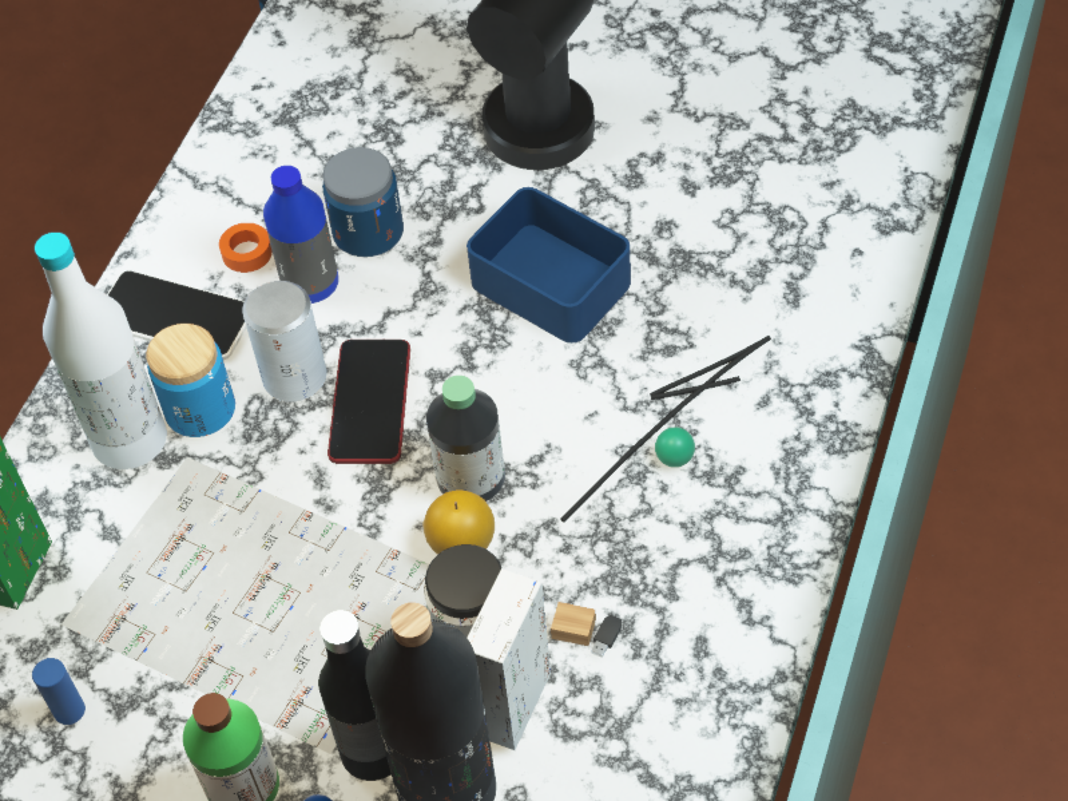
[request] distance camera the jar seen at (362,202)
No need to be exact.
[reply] Around 199 cm
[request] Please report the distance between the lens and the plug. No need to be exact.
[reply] Around 179 cm
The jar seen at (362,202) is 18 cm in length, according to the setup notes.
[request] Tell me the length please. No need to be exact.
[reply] 18 cm
